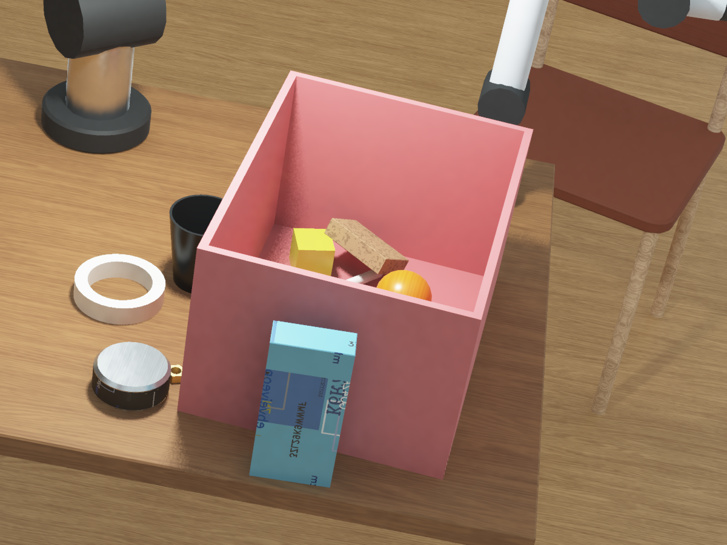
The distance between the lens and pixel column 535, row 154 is 3.37 metres.
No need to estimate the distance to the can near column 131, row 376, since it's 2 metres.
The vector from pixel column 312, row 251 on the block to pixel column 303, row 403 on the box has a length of 0.37 metres.
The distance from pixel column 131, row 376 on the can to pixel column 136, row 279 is 0.23 metres.
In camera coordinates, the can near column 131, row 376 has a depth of 2 metres.
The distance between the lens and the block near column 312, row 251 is 2.23 metres.
